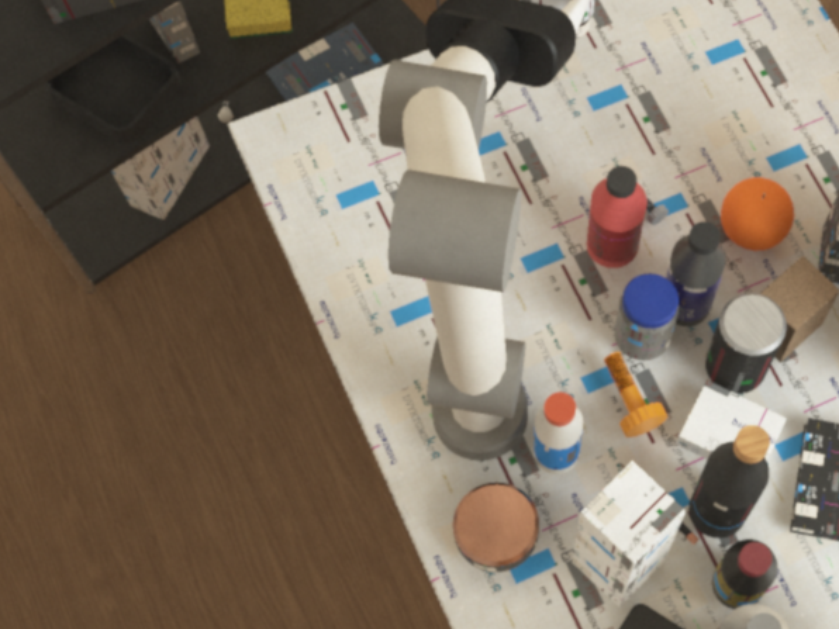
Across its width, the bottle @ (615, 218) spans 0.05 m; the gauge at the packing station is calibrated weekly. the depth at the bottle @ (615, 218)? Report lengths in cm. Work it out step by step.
True size = 5.0 cm (from the question)
Edge pixels: (590, 213), (642, 220)
Apparent size = √((642 − 590)² + (220 − 213)²) = 52 px
Focal length ≈ 1390 px
Depth = focal length × true size ÷ apparent size = 1390 × 5.0 ÷ 52 = 133.7 cm
